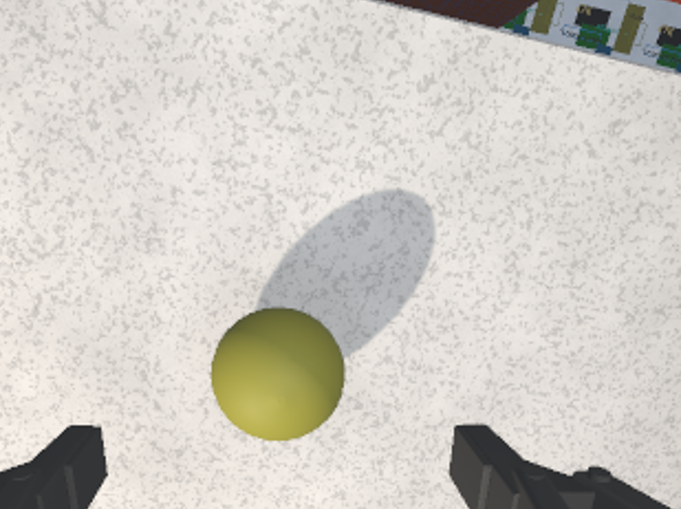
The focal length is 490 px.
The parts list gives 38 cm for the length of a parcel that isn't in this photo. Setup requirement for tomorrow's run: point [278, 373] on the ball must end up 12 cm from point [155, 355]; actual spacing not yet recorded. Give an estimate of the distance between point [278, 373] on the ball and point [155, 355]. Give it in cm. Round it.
Around 9 cm.
